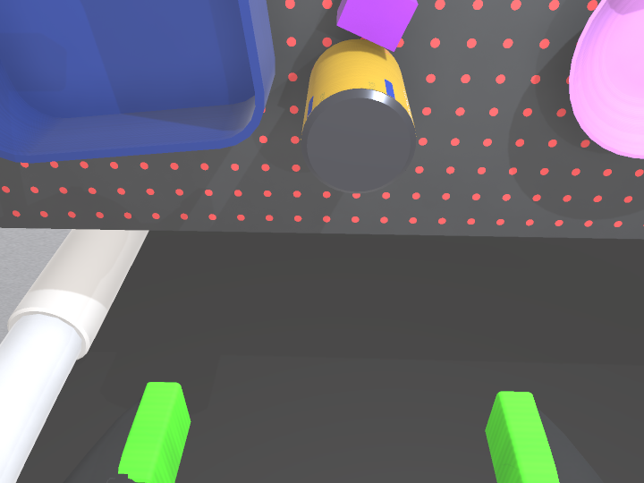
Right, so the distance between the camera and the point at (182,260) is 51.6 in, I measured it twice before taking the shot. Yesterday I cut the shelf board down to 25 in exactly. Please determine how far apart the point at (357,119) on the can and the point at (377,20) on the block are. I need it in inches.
4.1 in

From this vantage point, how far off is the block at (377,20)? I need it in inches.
17.4 in

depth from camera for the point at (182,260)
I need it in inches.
51.6 in

